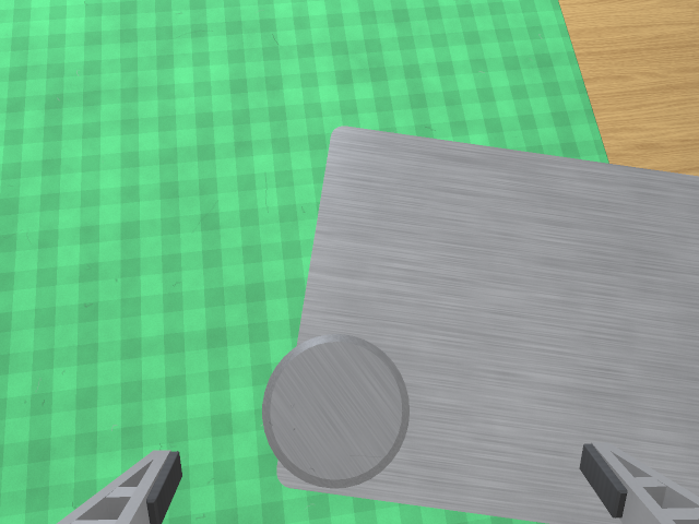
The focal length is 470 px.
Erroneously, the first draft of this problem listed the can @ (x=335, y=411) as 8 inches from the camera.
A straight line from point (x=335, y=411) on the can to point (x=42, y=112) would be 13.6 inches long.
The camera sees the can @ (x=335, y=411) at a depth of 8.1 inches.
